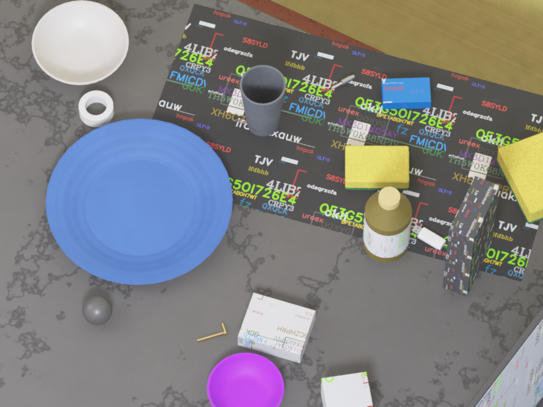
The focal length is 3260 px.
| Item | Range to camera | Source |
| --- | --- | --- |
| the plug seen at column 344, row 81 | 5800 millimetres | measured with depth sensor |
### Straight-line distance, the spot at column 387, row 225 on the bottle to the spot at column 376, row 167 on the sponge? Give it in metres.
Roughly 0.19 meters

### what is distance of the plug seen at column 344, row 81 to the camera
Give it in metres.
5.8 meters

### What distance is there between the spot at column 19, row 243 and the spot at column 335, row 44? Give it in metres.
Roughly 0.68 meters

